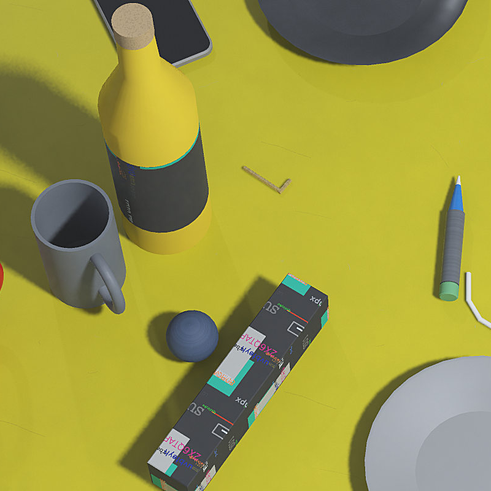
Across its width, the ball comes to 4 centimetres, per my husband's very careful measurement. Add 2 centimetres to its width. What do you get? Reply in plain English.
Going by the figure you gave, it's 6 centimetres.
